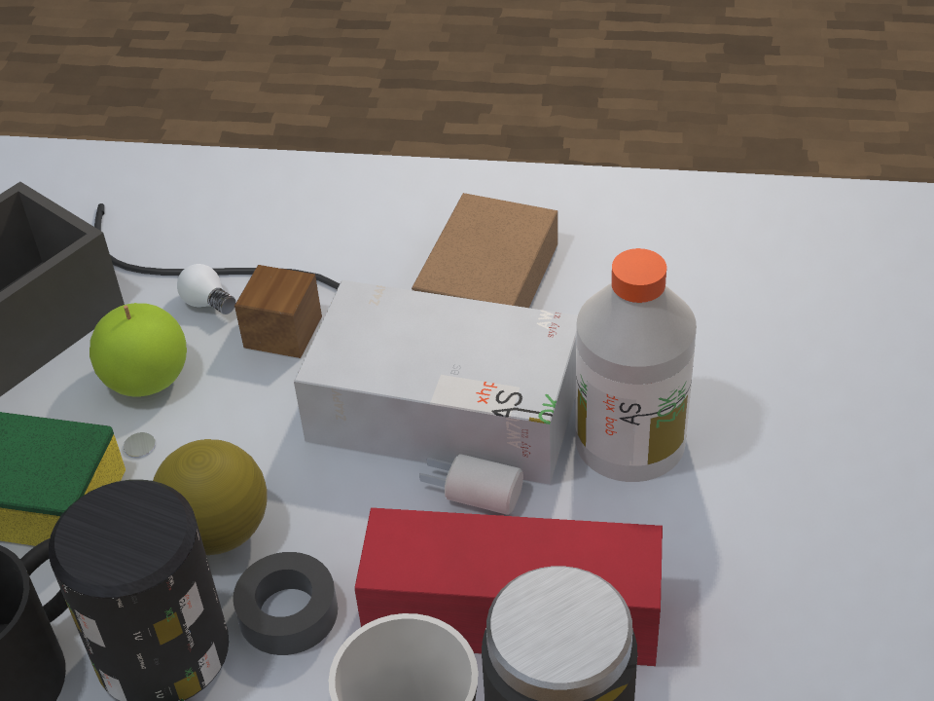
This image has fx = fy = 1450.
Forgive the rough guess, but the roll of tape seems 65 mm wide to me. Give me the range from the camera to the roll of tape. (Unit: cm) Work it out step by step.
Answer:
True span ≈ 5.6 cm
Edges: (236, 615), (335, 591)
Apparent span = sqrt((335 - 236)^2 + (615 - 591)^2) = 102 px
Depth = focal length * true span / apparent span = 1450 * 5.6 / 102 = 79.6 cm
